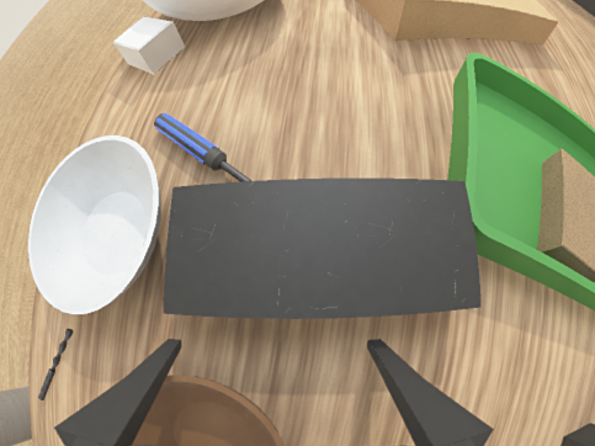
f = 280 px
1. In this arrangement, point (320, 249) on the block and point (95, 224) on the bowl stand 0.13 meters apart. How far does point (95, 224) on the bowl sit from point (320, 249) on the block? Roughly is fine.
0.13 meters
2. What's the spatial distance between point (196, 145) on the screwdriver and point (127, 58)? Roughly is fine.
0.12 meters
